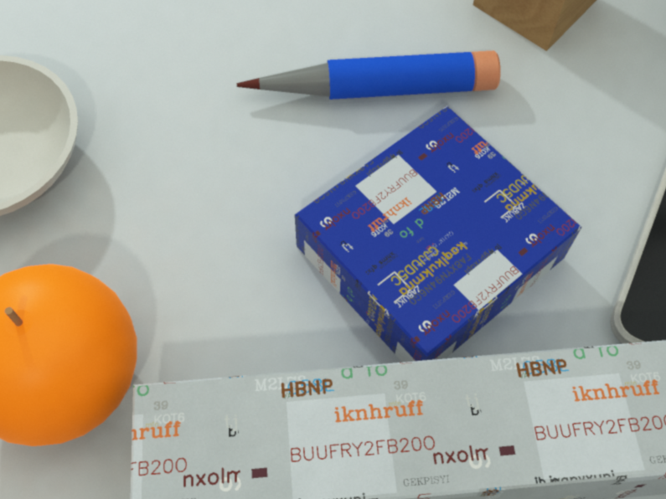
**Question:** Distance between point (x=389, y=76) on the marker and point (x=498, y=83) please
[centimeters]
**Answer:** Straight line: 5 cm.

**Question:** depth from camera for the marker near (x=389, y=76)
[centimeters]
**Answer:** It's about 37 cm away.

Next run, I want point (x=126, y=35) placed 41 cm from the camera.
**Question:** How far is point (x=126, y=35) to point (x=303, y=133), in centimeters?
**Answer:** Looks like 10 cm.

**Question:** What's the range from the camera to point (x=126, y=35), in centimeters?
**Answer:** It's roughly 40 cm from the lens.

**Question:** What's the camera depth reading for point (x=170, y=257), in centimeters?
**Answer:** Roughly 35 cm.

